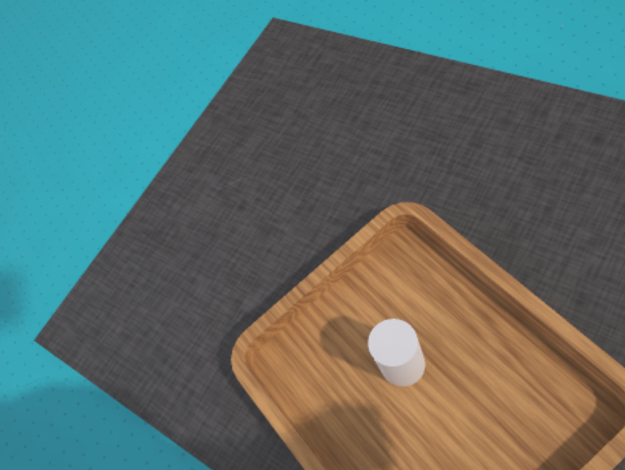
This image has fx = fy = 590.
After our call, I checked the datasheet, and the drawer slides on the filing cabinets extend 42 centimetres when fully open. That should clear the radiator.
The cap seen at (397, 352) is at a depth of 23 centimetres.
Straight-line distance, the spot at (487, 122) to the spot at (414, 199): 6 centimetres.
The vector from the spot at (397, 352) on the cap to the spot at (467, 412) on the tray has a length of 4 centimetres.
